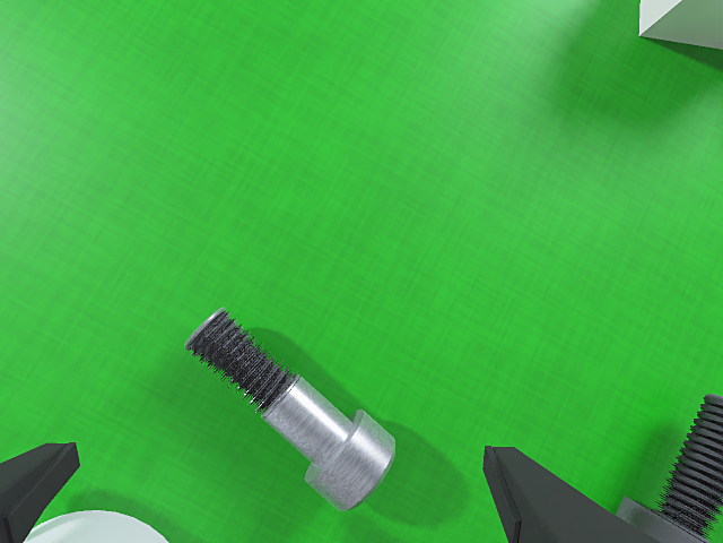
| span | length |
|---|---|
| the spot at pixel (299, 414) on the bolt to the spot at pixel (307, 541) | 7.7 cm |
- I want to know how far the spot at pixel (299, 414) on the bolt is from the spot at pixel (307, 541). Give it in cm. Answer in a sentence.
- It comes to 7.7 cm.
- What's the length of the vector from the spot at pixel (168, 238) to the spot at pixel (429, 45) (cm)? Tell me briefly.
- Straight line: 17.8 cm.
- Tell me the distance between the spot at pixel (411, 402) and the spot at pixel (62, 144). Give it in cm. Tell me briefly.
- Straight line: 22.3 cm.
